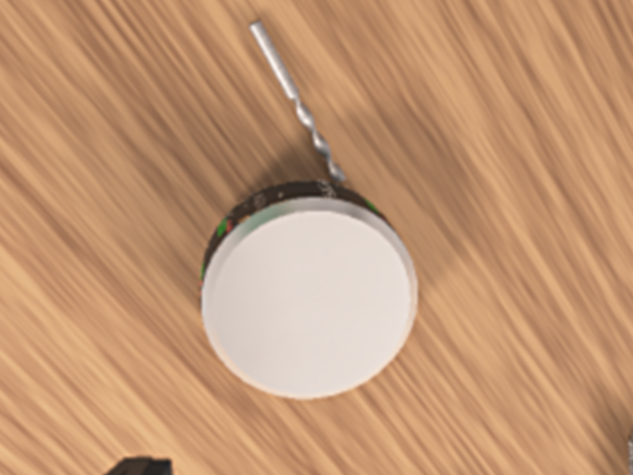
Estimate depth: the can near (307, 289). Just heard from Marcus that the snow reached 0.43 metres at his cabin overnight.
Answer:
~0.368 metres.
